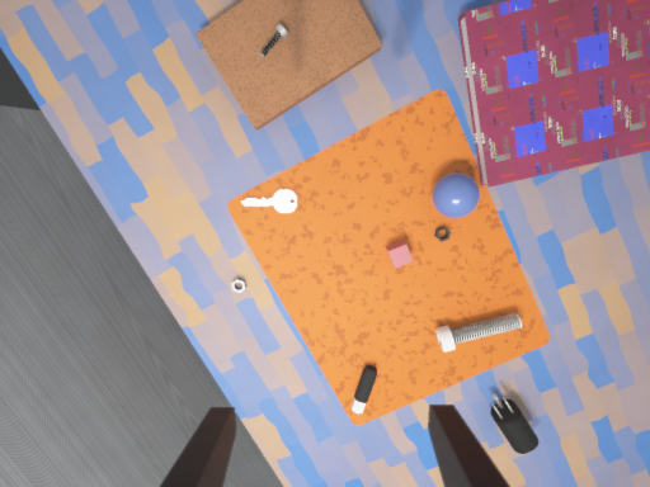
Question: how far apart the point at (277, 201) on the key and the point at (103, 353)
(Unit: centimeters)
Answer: 49.2 centimetres

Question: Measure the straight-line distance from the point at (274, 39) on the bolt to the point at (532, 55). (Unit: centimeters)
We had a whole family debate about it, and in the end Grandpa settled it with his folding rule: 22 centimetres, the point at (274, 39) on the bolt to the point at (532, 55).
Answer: 22 centimetres

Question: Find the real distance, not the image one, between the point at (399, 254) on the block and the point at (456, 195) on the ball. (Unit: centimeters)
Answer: 7.7 centimetres

